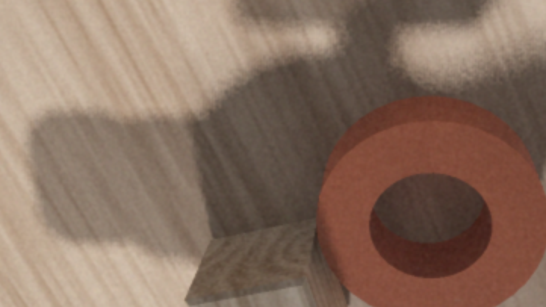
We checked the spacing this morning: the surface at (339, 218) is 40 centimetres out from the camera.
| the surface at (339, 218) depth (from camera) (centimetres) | 40 |
